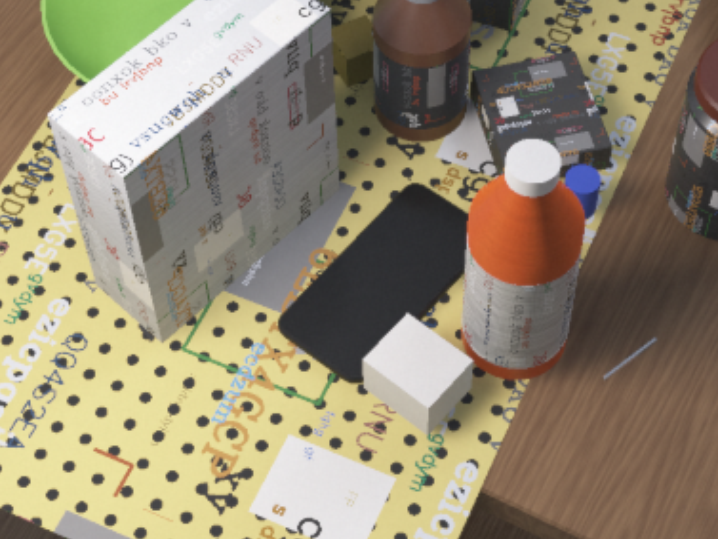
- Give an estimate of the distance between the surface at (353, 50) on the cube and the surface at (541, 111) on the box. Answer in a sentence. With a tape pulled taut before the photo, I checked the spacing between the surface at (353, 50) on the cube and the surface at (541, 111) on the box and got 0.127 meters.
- That's given as 0.127 meters.
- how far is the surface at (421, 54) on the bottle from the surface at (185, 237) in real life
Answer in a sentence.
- It comes to 0.183 meters.
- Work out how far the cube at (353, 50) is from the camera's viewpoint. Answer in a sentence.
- The depth is 1.075 meters.
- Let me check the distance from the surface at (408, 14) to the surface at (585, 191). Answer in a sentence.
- I get 0.15 meters.
